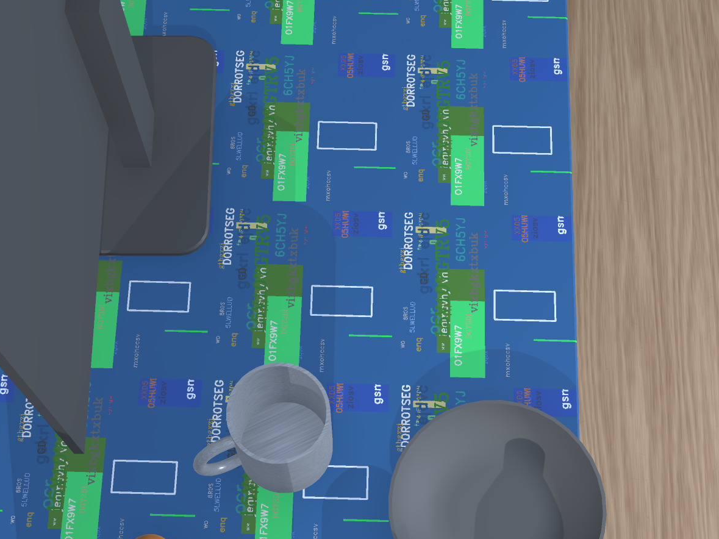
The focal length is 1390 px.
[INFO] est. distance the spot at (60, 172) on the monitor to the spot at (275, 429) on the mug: 310 millimeters
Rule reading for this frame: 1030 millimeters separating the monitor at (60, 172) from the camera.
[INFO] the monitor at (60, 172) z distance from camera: 1030 millimeters
